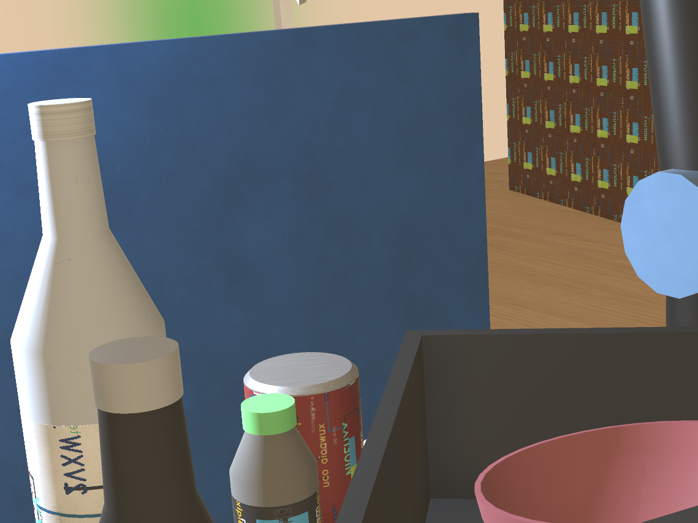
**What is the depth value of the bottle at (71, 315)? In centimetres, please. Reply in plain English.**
Estimated at 53.2 centimeters.

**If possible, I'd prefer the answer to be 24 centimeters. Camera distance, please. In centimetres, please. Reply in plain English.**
Maybe 53.2 centimeters.

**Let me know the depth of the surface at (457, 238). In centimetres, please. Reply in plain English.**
The depth is 121.8 centimeters.

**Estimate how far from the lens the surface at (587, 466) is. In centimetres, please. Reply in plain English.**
Roughly 60.5 centimeters from the viewpoint.

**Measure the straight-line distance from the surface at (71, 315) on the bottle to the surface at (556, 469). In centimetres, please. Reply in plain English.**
It's about 26.6 centimeters.

